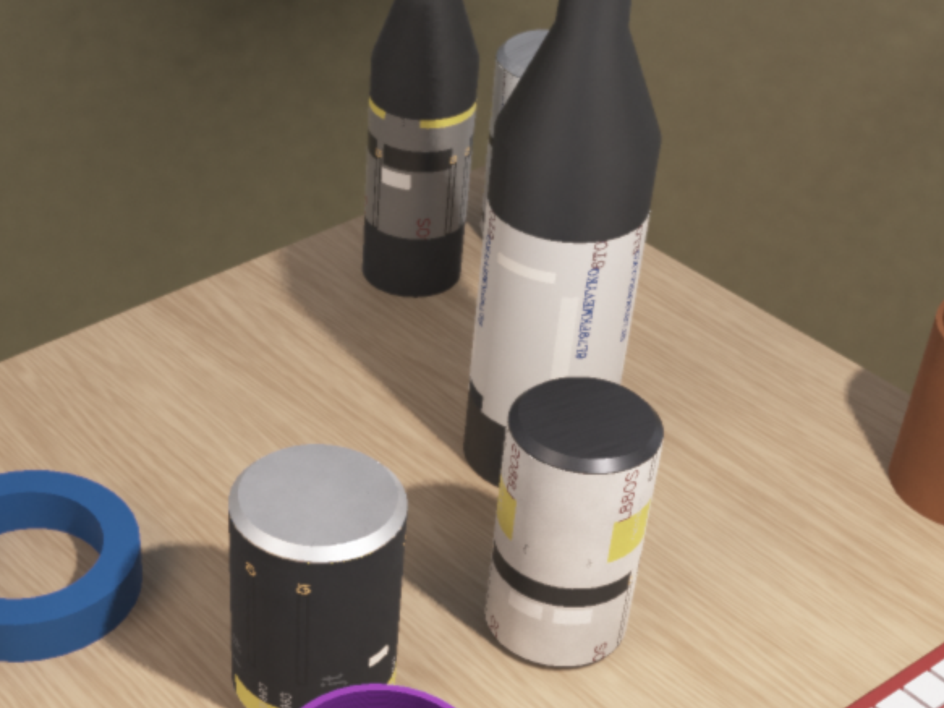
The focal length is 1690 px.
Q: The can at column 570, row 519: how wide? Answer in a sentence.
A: Width-wise, the can at column 570, row 519 comes in at 6.4 centimetres.
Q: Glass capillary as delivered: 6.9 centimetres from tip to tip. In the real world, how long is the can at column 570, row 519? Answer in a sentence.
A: The longest visible dimension of the can at column 570, row 519 is 13.2 centimetres.
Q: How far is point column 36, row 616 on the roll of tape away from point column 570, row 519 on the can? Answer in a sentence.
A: A straight line from point column 36, row 616 on the roll of tape to point column 570, row 519 on the can would be 24.2 centimetres long.
